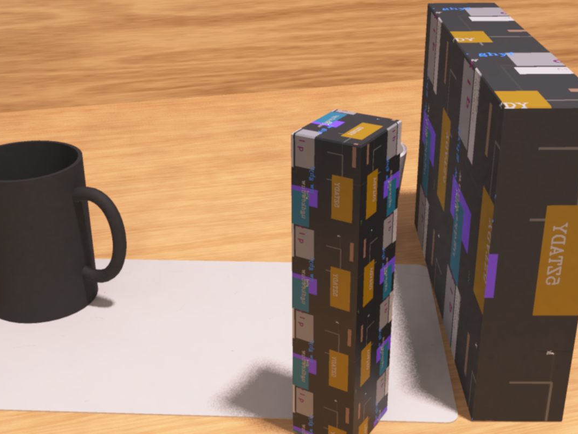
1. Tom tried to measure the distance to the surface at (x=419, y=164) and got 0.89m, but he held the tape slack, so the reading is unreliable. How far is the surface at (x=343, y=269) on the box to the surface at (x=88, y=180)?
0.492m
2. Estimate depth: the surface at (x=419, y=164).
0.724m
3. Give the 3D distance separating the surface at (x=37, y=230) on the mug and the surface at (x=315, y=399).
0.235m
